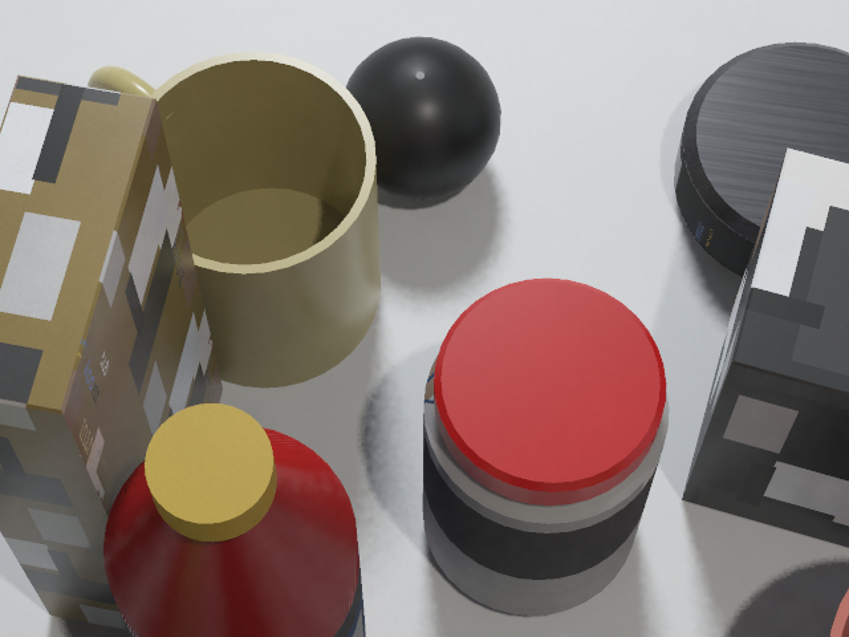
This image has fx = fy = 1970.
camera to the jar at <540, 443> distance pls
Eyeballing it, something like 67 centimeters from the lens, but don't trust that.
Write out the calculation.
True size ≈ 6.9 cm
Opposite edges: (423, 446), (662, 446)
Size in the image = 662 − 423 = 239 px
Depth = focal length × true size ÷ size in the image = 1970 × 6.9 ÷ 239 = 56.9 cm
